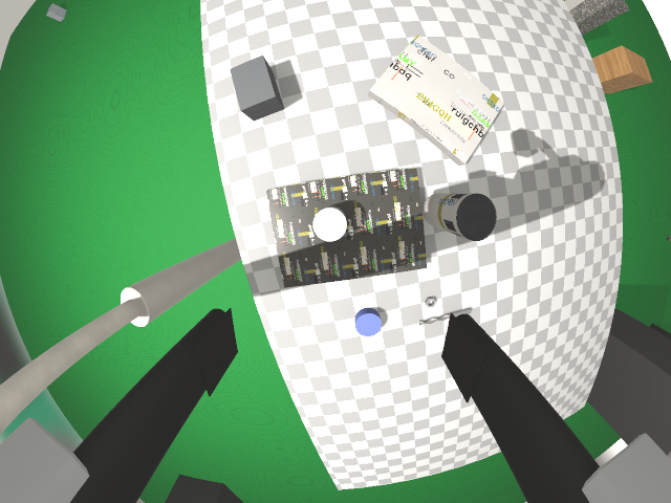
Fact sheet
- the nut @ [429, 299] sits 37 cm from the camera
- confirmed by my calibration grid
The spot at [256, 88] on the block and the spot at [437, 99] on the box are 23.9 cm apart.
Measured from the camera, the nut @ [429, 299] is 37 cm away.
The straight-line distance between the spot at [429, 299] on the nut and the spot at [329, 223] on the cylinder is 19.4 cm.
